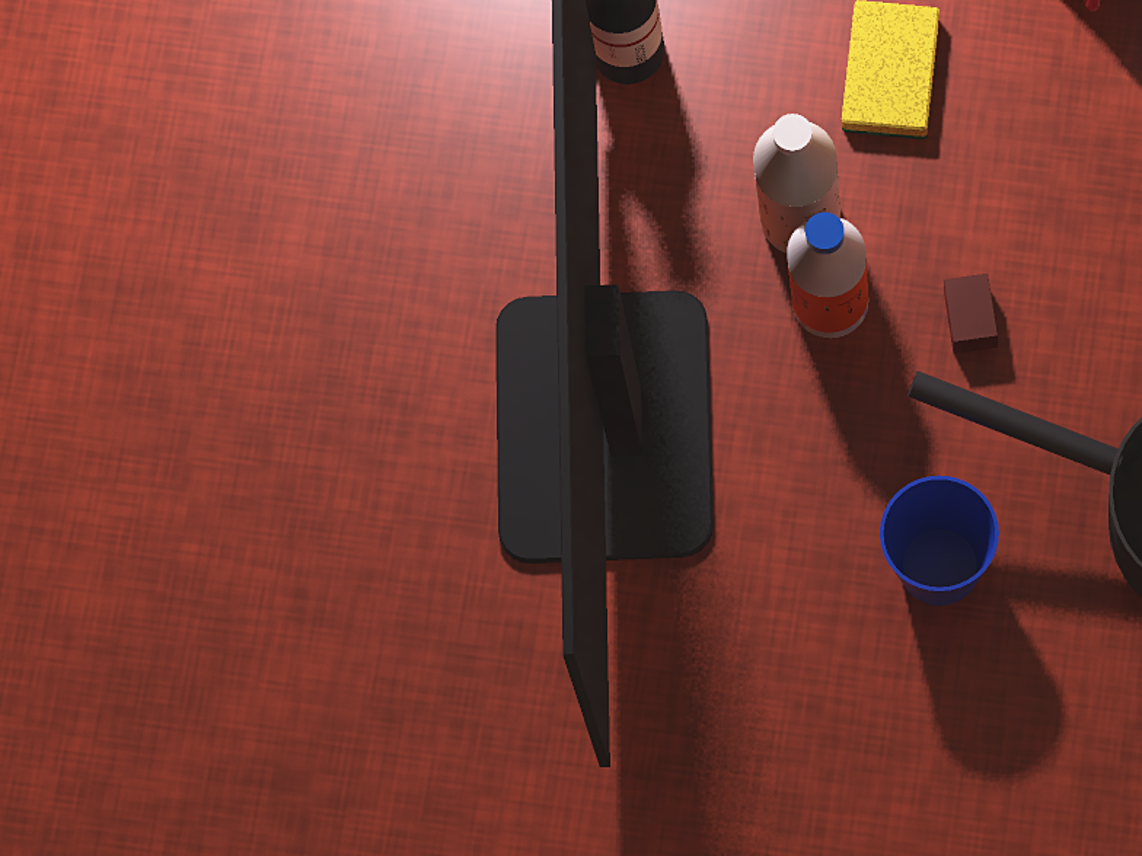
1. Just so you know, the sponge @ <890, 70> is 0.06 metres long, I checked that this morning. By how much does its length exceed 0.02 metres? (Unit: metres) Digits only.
0.04
